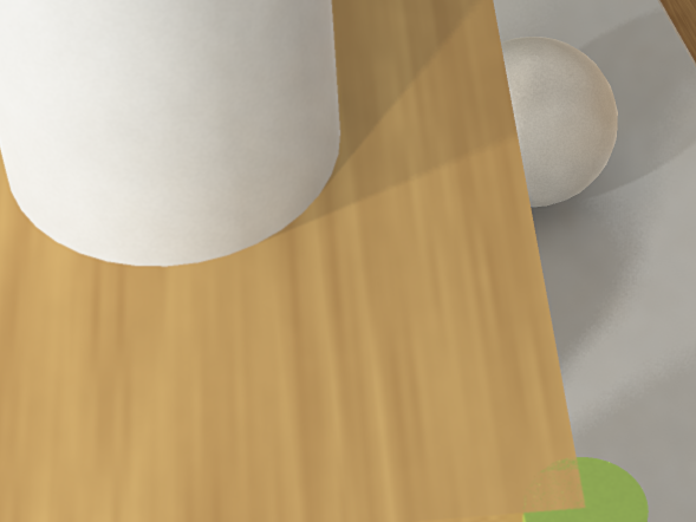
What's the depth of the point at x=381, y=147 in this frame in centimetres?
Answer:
37.5
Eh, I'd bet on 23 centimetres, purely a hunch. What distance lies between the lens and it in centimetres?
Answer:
37.5
